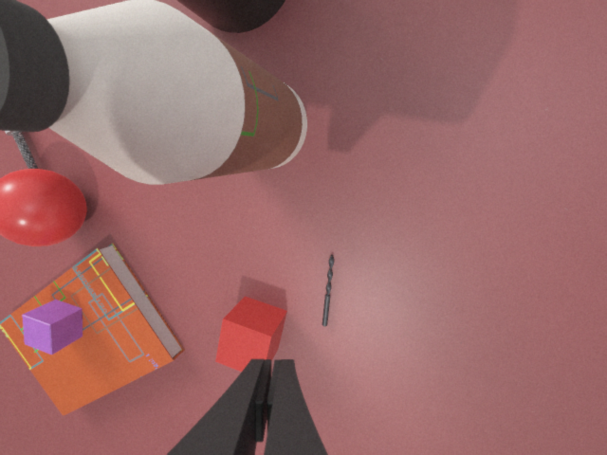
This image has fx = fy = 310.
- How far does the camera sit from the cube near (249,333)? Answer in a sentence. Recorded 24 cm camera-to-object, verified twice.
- Measured from the camera, the cube near (249,333) is 24 cm away.
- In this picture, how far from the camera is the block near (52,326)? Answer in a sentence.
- The range from the camera to the block near (52,326) is 28 cm.
